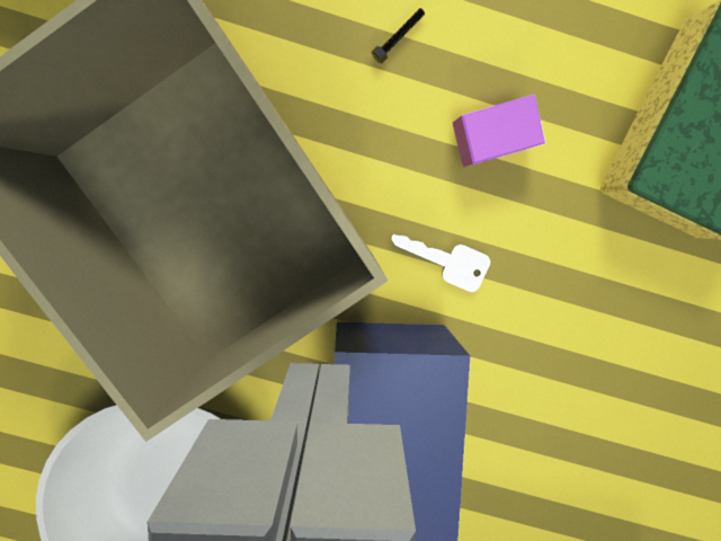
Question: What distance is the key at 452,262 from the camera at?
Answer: 23.1 cm

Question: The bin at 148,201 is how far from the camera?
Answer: 22.3 cm

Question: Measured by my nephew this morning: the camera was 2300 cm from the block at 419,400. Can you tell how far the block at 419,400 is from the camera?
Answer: Roughly 19.2 cm. The 2300 cm figure must have the wrong number or unit.

